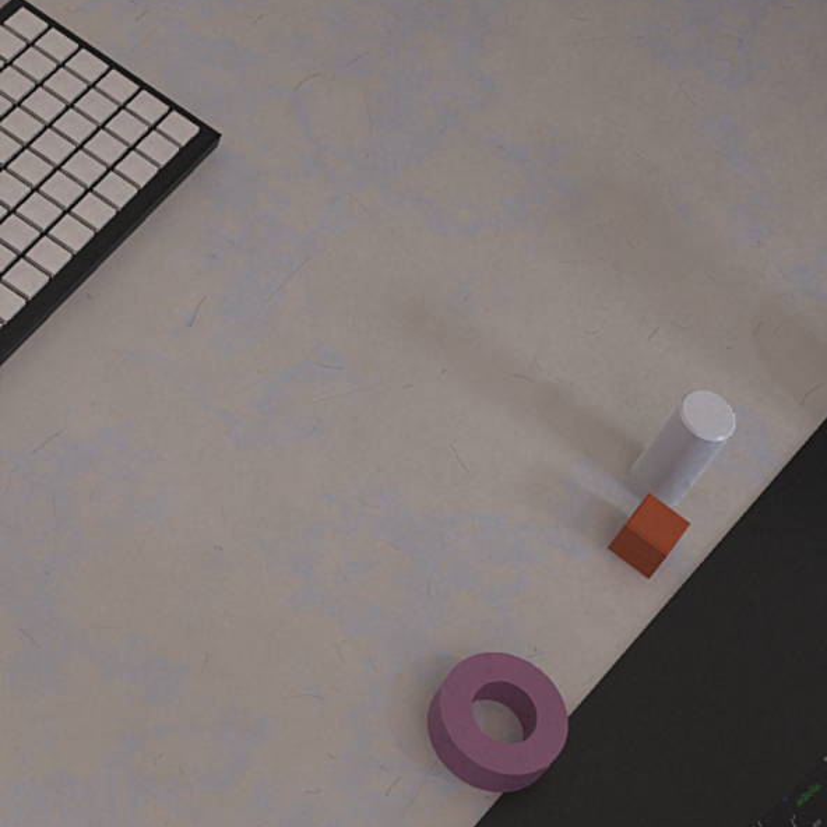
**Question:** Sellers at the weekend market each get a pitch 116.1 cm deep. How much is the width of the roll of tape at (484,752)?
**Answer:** About 6.1 cm.

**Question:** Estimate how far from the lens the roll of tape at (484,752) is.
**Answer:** About 102.1 cm.

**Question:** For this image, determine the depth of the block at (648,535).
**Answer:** About 111.6 cm.

